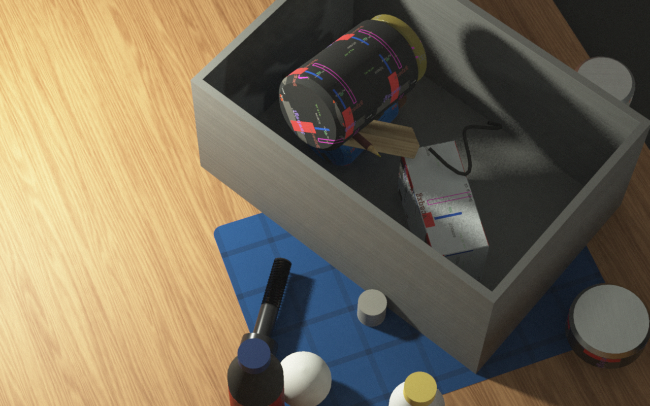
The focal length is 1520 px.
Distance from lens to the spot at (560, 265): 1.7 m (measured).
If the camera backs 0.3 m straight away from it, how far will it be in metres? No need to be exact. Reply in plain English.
That comes to 2 m.
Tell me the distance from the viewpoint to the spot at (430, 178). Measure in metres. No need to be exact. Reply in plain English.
1.7 m from the camera.
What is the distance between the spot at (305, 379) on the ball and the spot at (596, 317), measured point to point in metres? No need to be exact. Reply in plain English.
I get 0.3 m.
